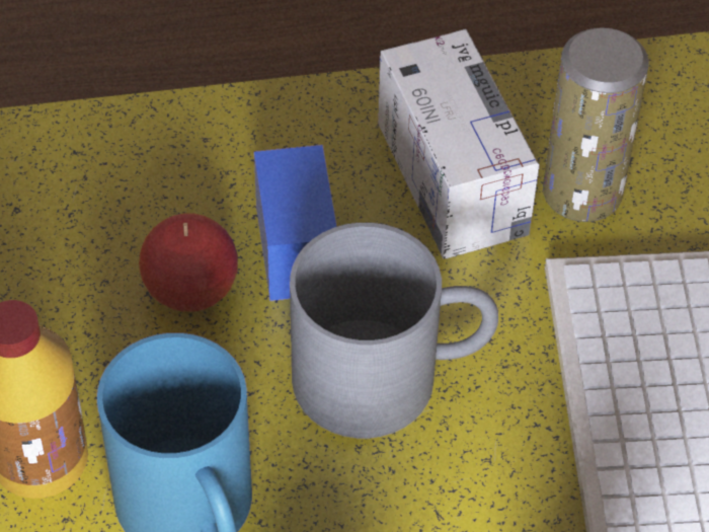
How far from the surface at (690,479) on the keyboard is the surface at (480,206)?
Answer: Around 21.8 cm, point to point.
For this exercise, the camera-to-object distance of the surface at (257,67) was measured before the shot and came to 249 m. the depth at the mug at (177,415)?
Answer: Its depth is about 117 cm.
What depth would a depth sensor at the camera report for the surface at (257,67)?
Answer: I think there's been a mix-up: it looks like 249 cm, not 249 m.
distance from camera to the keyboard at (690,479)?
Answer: Estimated at 116.3 cm.
